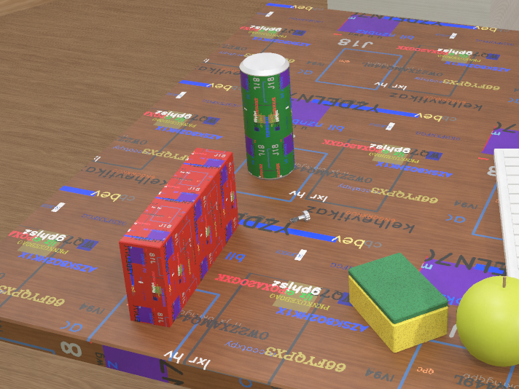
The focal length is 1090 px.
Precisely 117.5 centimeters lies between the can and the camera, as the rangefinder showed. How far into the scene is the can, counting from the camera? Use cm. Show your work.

Distance ≈ 117.5 cm (given)
Answer: 117.5 cm
